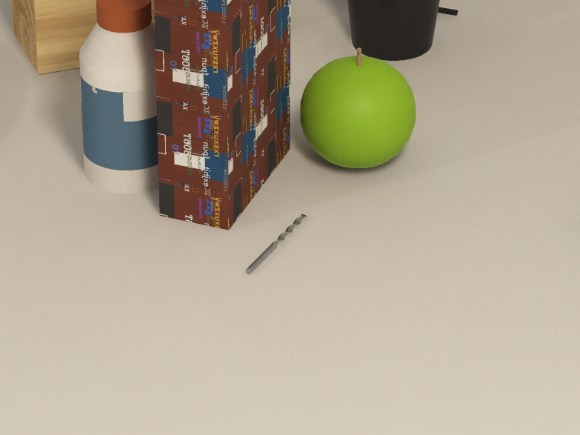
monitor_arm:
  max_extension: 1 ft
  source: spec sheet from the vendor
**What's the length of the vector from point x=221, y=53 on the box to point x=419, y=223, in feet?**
0.5

